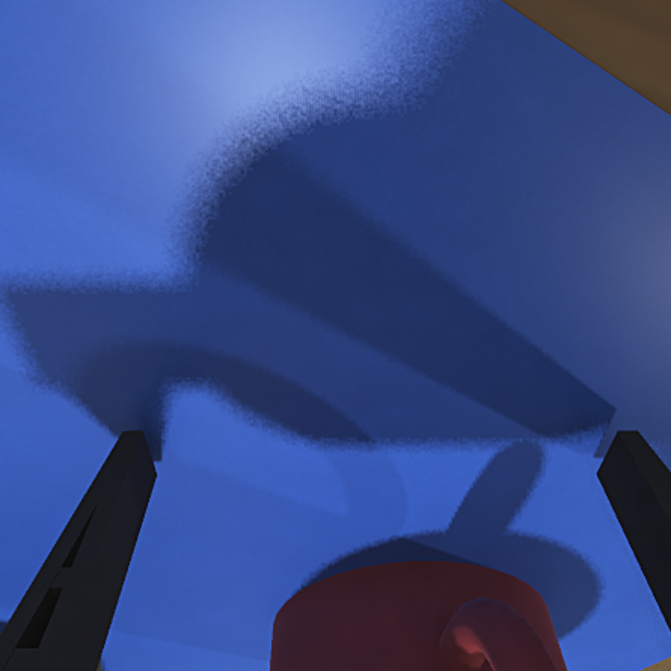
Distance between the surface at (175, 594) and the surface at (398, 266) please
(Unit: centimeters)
11.7 centimetres
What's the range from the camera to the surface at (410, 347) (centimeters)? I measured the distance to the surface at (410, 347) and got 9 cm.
9 centimetres
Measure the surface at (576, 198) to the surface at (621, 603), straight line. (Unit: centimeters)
13.3 centimetres
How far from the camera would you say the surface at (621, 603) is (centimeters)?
15.1 centimetres
